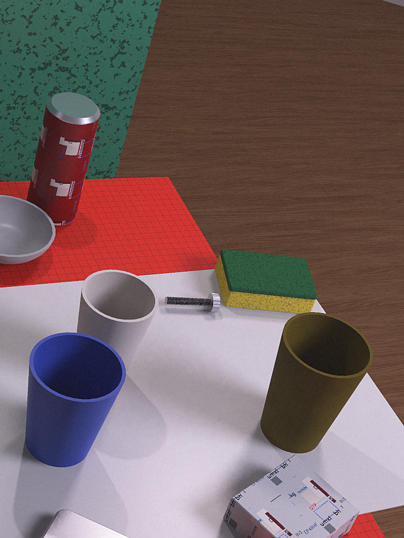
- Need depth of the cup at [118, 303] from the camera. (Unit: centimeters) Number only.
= 105.1
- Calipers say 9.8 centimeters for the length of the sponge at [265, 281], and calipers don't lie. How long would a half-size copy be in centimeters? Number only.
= 4.9
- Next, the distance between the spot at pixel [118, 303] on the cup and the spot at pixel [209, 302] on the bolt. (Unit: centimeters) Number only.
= 13.6
